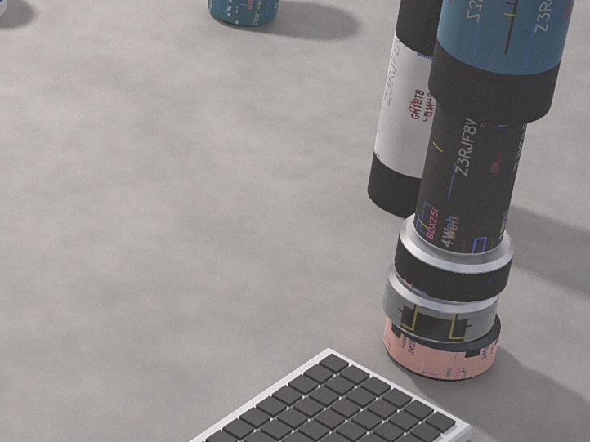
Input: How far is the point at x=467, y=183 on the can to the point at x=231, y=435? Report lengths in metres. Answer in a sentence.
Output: The 3D distance between the point at x=467, y=183 on the can and the point at x=231, y=435 comes to 0.24 m.
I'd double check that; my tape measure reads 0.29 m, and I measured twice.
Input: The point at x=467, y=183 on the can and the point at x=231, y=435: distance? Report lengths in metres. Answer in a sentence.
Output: Going straight from the point at x=467, y=183 on the can to the point at x=231, y=435 covers 0.29 m.
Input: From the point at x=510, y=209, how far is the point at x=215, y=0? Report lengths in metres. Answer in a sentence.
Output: Going straight from the point at x=510, y=209 to the point at x=215, y=0 covers 0.45 m.
